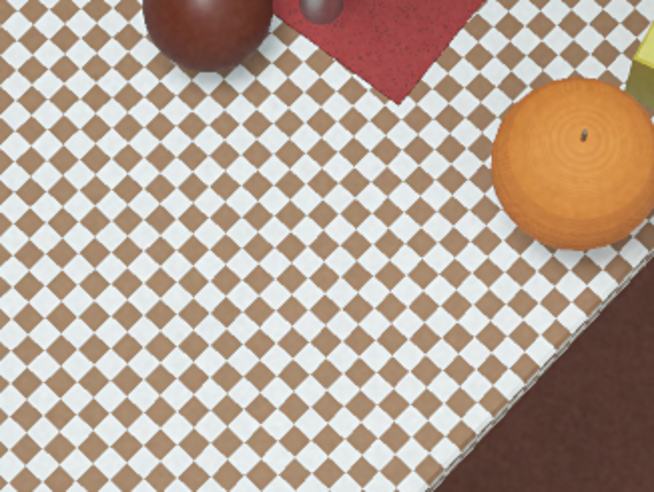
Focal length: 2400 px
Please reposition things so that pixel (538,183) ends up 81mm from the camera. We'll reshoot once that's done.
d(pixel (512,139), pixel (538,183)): 23mm
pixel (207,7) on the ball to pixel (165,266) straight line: 116mm
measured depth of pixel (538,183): 990mm
